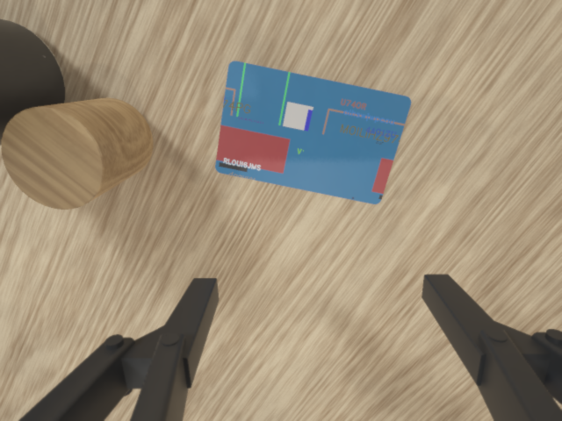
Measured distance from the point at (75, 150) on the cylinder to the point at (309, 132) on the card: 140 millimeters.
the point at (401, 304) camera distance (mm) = 293
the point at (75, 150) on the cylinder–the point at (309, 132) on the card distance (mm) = 140
